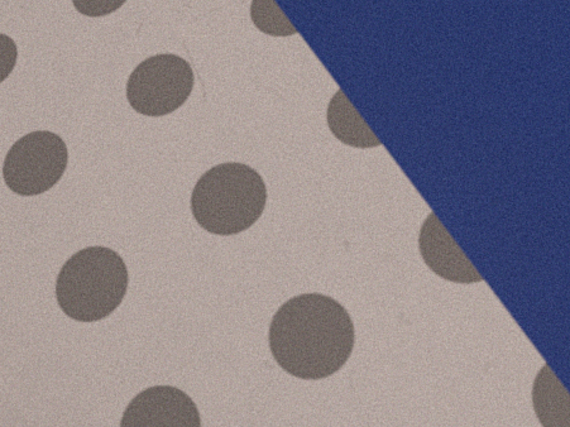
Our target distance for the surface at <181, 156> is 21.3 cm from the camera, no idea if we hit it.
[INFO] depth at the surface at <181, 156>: 18.9 cm
